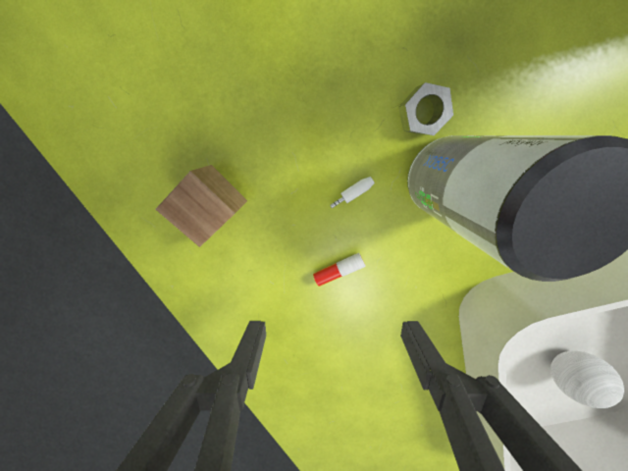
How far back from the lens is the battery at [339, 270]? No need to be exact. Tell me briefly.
The depth is 9 inches.
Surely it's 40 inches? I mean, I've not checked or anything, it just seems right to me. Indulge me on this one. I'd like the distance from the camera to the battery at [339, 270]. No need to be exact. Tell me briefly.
The battery at [339, 270] sits about 9 inches away.
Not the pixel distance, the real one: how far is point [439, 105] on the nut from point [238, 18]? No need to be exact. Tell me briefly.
roughly 6 inches
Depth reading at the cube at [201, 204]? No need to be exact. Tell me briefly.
Approximately 7 inches.
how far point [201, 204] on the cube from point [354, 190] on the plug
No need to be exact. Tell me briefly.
5 inches or so.
